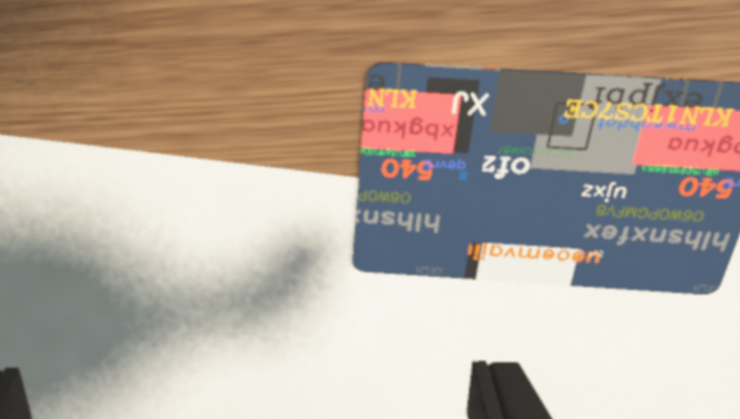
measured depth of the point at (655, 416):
22.6 cm.
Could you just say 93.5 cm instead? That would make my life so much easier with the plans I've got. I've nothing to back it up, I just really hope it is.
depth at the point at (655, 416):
22.6 cm.
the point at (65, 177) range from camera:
18.5 cm.
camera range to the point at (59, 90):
17.3 cm.
